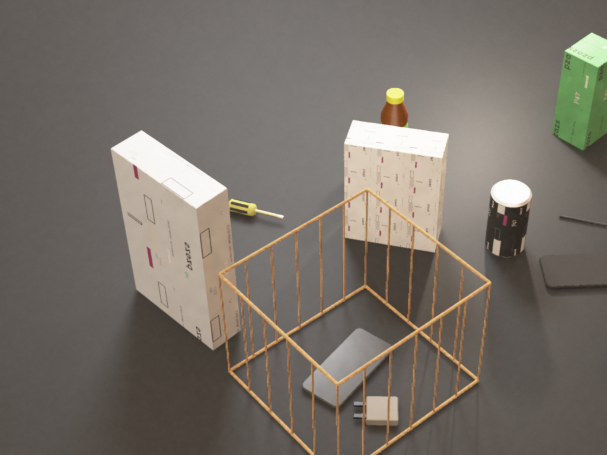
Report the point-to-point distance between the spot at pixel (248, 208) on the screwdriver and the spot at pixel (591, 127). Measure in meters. ~0.65 m
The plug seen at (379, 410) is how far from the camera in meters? Depth: 1.68 m.
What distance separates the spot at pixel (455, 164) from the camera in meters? Maybe 2.1 m.
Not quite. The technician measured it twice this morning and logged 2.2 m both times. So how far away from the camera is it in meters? It's 2.2 m away.
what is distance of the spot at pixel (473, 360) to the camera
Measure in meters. 1.85 m.
